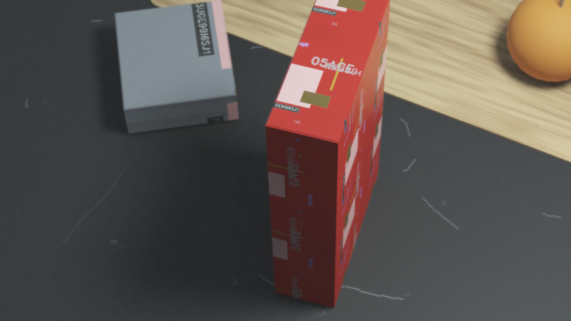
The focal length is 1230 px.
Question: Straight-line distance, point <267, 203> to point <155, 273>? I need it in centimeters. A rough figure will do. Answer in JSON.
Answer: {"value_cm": 8}

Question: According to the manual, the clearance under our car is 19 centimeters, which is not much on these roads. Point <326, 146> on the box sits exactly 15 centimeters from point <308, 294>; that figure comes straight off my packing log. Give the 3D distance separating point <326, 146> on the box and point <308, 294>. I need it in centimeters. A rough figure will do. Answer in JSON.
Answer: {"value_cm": 15}

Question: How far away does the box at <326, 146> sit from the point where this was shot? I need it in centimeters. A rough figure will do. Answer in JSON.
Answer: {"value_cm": 57}

